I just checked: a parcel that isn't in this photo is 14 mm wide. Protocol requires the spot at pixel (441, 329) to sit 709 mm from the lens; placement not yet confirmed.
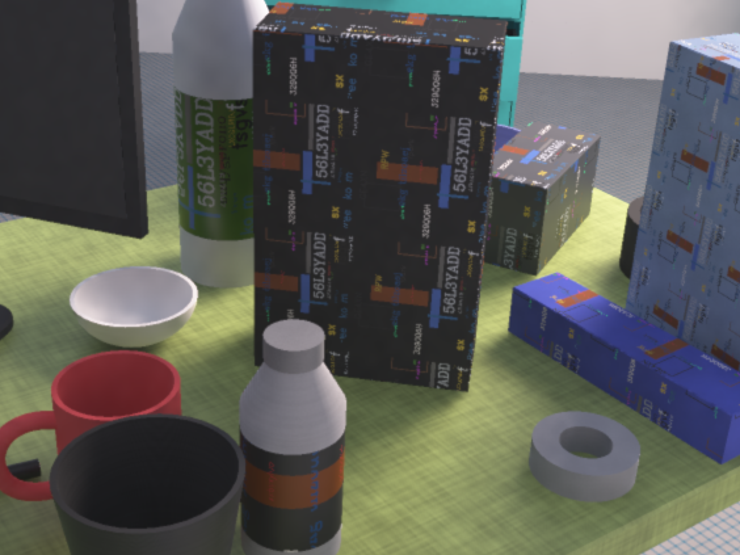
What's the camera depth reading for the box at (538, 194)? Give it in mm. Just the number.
872
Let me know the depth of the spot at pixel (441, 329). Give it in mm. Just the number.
732
